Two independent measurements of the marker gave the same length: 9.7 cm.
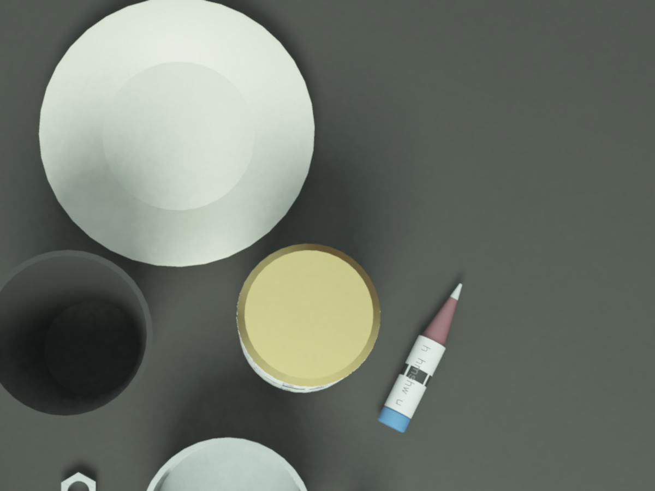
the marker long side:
9.7 cm
